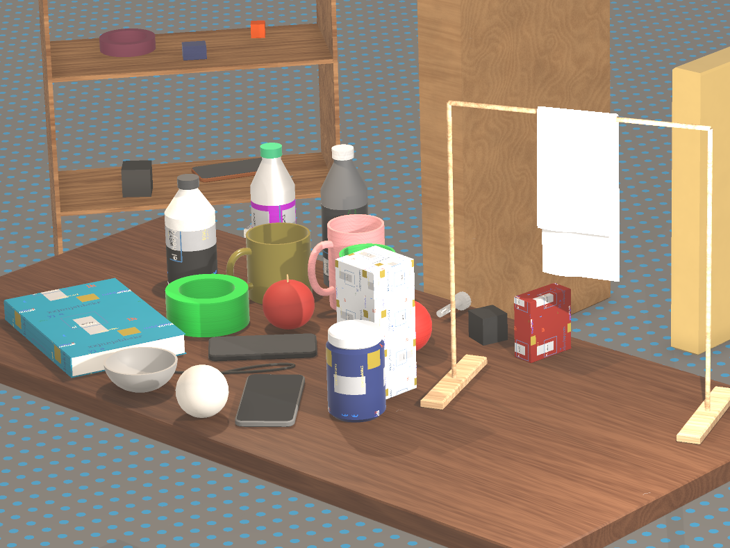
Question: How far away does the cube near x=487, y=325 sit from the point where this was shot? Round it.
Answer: 15ft

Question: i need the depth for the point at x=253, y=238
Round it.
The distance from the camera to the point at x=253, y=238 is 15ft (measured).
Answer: 15ft

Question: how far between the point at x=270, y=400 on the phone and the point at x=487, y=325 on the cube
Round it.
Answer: 1ft

